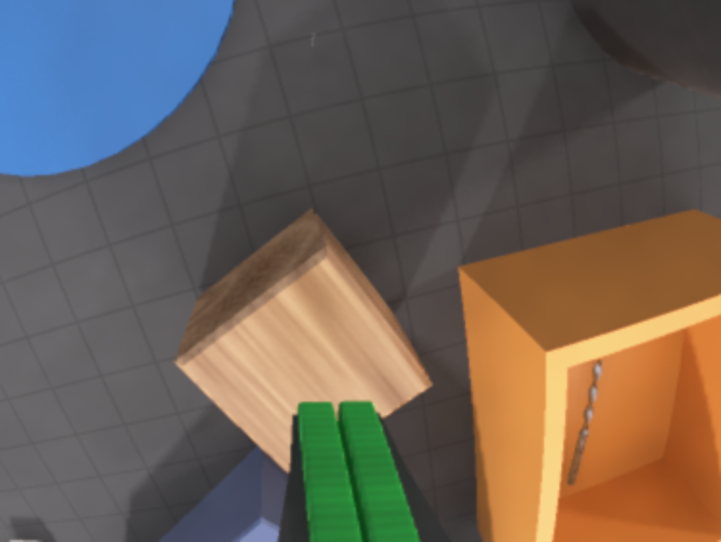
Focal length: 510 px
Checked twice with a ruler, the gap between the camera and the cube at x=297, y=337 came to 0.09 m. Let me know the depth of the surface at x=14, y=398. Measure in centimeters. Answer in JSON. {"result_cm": 12.1}
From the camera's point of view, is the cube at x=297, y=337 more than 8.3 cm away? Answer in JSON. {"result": true}
